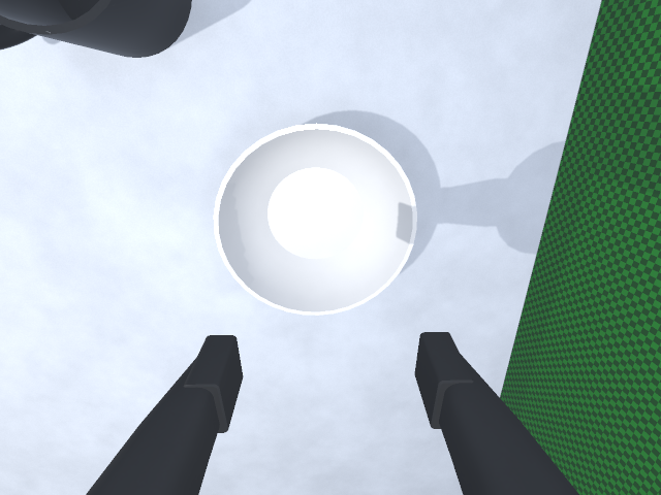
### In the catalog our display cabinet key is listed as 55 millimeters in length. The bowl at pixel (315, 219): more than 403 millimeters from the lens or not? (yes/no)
No.

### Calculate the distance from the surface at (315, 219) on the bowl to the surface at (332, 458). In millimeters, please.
276

